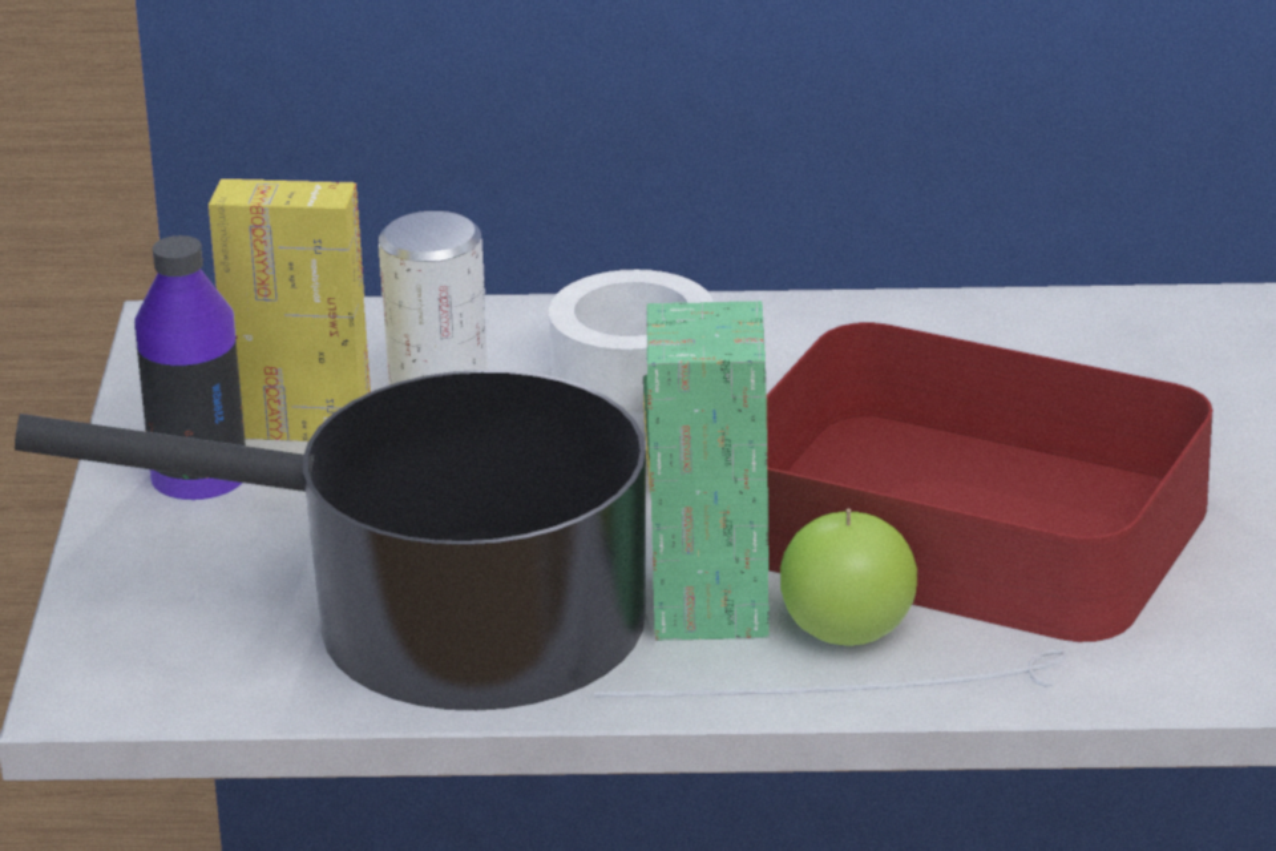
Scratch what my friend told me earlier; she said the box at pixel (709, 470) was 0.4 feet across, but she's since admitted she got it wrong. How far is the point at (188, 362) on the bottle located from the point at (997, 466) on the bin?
1.7 feet

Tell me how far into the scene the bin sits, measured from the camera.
7.8 feet

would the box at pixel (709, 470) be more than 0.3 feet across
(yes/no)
no

